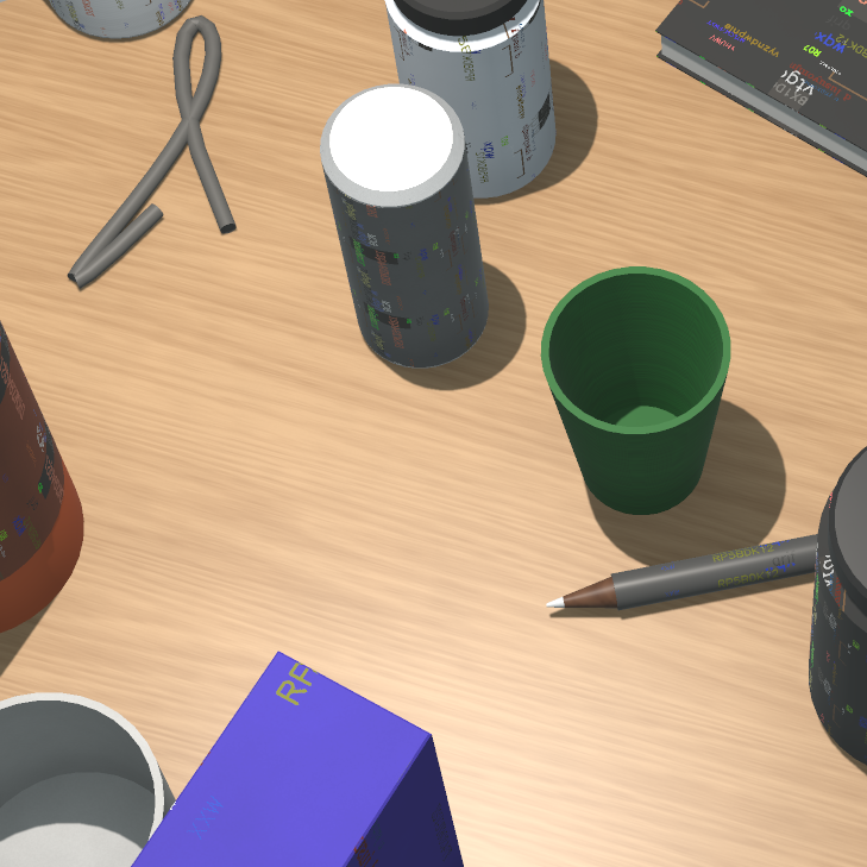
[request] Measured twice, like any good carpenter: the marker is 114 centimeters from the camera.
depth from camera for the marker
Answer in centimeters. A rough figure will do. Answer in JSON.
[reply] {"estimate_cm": 114}
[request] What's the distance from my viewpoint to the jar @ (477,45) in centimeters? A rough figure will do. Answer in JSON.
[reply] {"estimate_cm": 113}
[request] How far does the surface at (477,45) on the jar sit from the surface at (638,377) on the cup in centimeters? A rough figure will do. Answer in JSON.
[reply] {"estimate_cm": 14}
